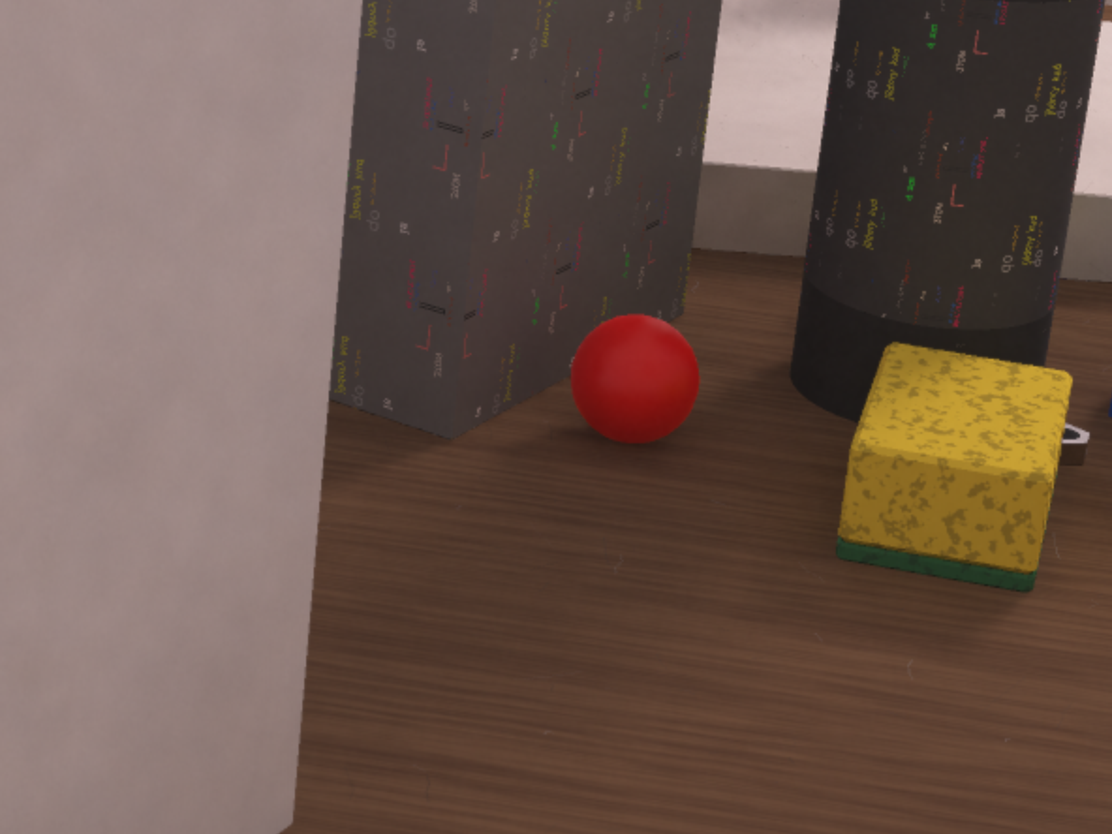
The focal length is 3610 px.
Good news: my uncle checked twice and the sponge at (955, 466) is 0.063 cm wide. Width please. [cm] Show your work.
0.063 cm can't be right, so I'll go by the picture.
Distance from the camera ≈ 111.1 cm
Edge pixels: (851, 447), (1054, 483)
Span in the image = √((1054 − 851)² + (483 − 447)²) = 206 px
Physical span = distance from the camera × span in the image / focal length = 111.1 × 206 / 3610 = 6.3 cm
